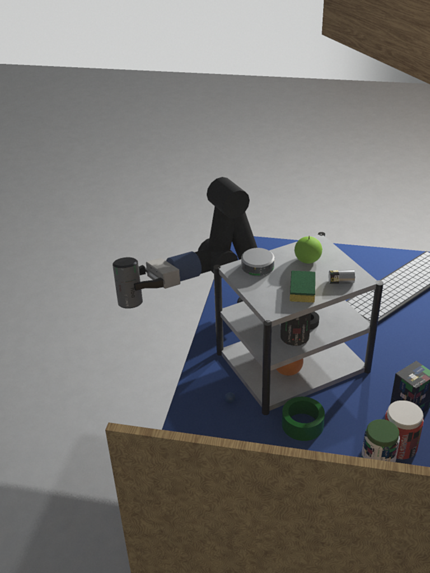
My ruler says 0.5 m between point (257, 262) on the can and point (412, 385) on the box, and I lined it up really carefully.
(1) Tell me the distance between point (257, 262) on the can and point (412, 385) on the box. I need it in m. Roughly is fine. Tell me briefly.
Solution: It comes to 0.5 m.
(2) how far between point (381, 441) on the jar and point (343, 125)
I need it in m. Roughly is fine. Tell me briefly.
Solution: Straight line: 4.1 m.
